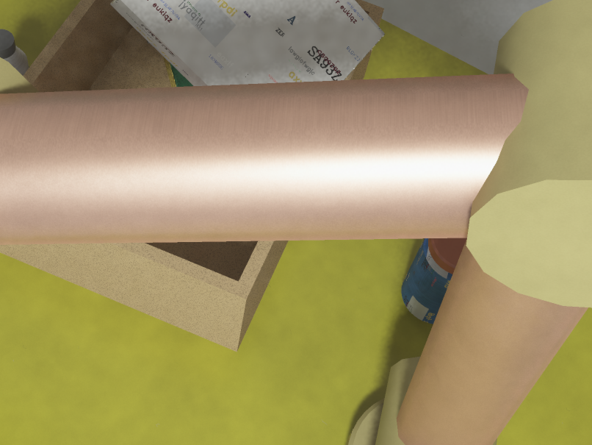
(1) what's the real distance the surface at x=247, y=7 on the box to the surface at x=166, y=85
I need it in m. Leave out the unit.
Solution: 0.222
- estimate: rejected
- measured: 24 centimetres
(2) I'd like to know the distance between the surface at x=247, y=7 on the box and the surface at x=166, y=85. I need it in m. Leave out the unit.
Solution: 0.24
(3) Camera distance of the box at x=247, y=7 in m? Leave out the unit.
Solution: 0.932
